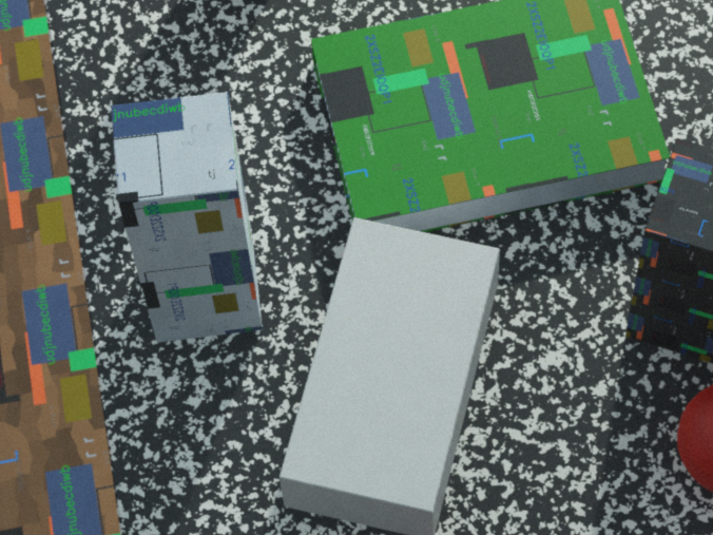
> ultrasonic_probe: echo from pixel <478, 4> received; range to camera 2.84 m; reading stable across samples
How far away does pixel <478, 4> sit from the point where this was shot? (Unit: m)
2.84 m
